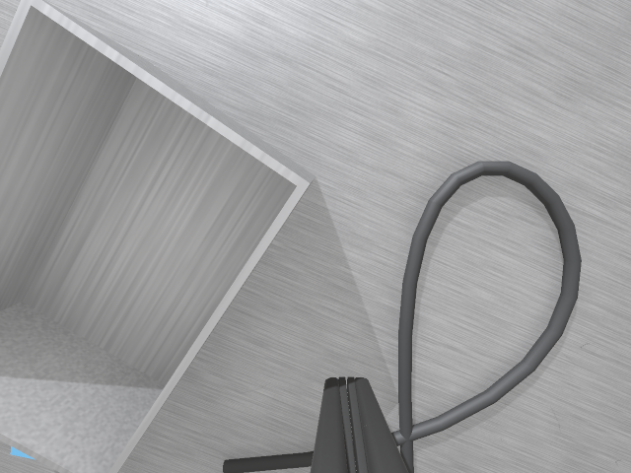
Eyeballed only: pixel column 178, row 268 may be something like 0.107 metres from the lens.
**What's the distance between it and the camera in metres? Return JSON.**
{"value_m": 0.119}

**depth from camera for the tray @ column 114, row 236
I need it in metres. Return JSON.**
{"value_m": 0.117}

